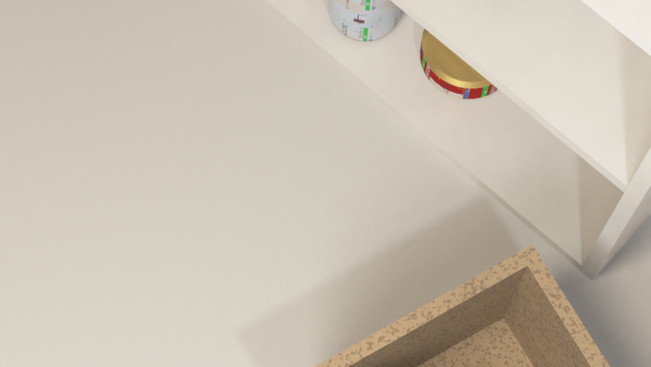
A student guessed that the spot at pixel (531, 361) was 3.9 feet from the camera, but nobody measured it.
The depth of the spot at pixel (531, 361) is 4.7 feet.
